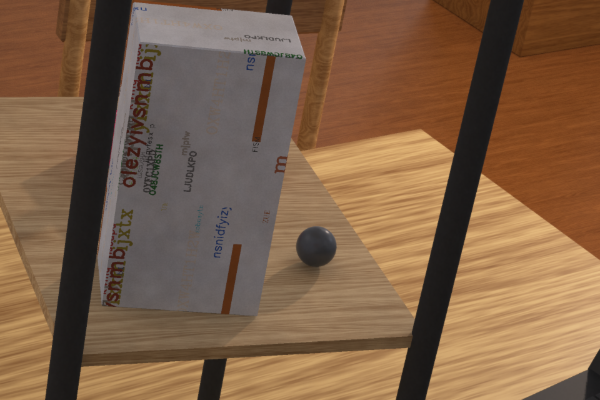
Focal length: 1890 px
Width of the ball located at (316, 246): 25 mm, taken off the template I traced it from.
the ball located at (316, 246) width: 25 mm.
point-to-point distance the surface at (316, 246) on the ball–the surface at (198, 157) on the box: 137 mm.
